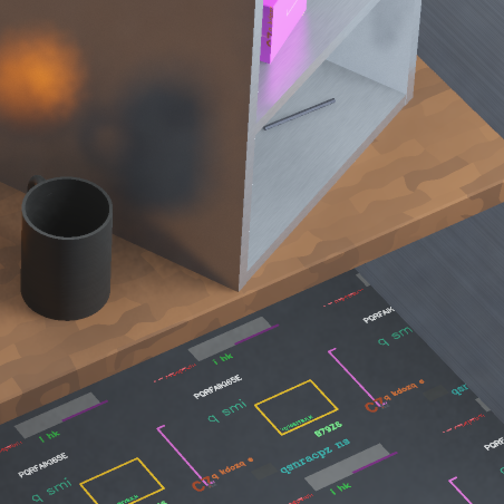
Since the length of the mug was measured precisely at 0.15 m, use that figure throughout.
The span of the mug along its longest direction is 0.15 m.
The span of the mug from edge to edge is 0.09 m.
